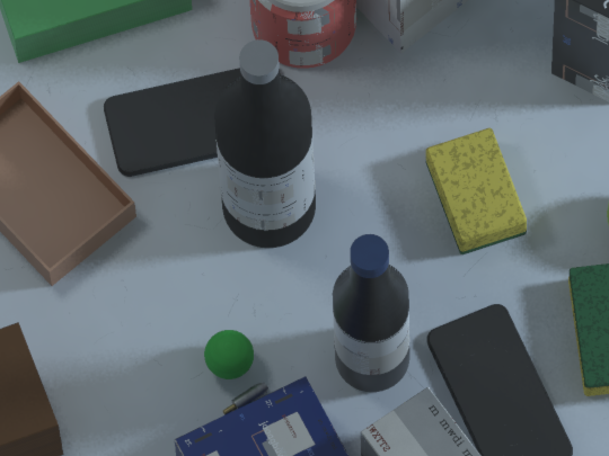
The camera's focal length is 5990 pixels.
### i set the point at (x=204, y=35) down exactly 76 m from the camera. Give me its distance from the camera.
76 m can't be right. It looks like about 4.91 m.

